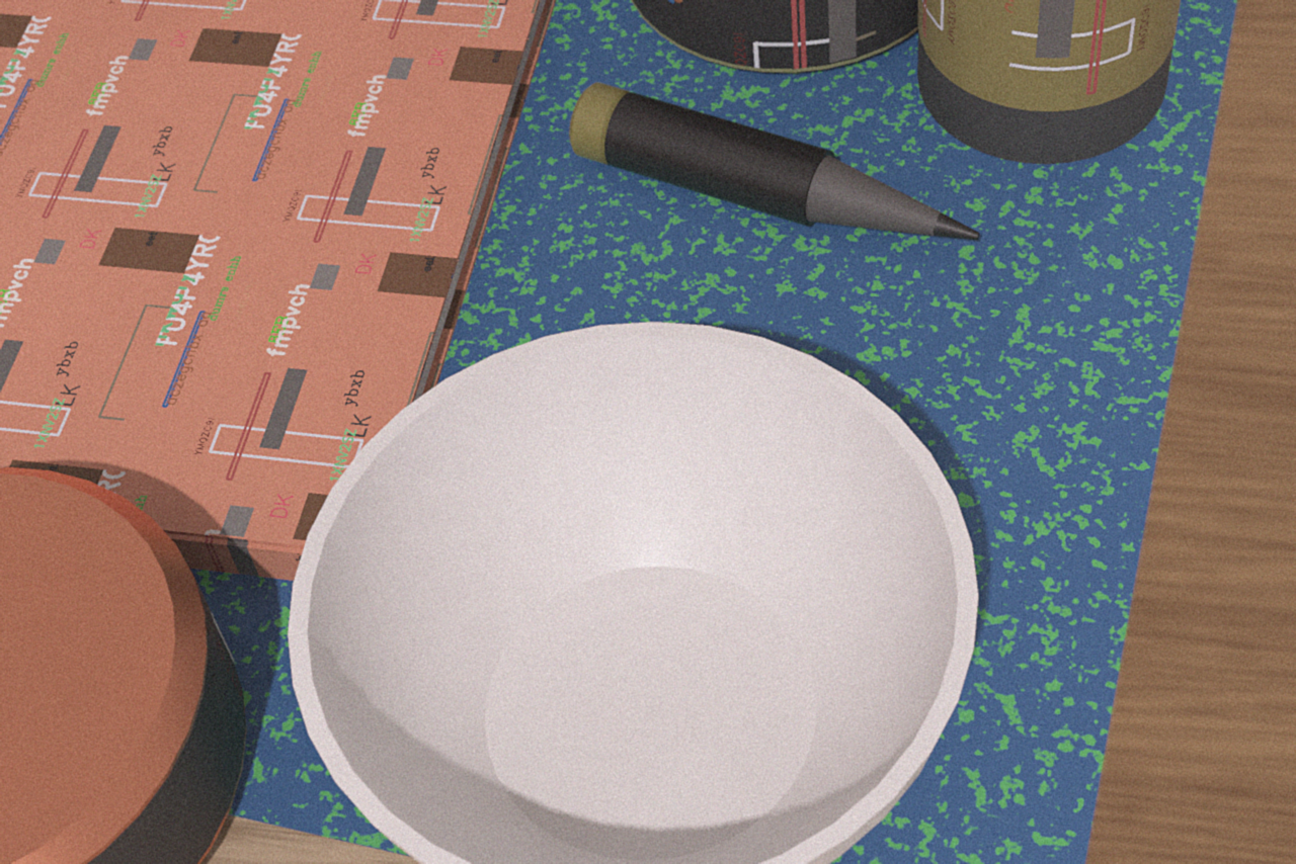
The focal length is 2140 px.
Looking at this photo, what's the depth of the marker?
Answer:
41.8 cm
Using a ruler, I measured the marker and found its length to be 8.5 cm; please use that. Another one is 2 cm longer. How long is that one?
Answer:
10.5 cm
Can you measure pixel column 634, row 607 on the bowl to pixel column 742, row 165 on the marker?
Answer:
9.7 cm
